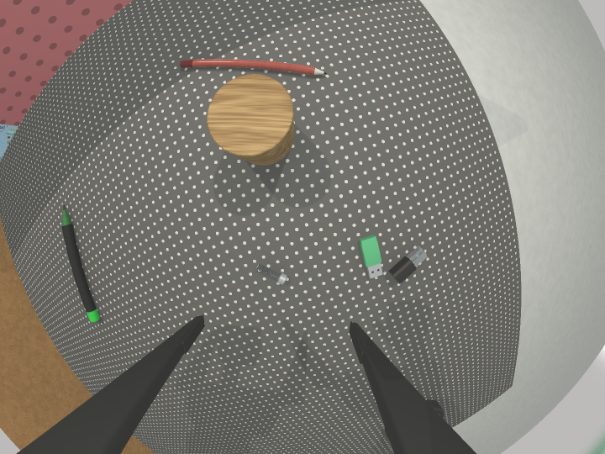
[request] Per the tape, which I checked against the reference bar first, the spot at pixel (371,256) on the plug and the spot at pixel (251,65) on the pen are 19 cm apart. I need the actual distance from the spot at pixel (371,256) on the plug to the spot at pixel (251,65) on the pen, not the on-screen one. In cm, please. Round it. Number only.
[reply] 19
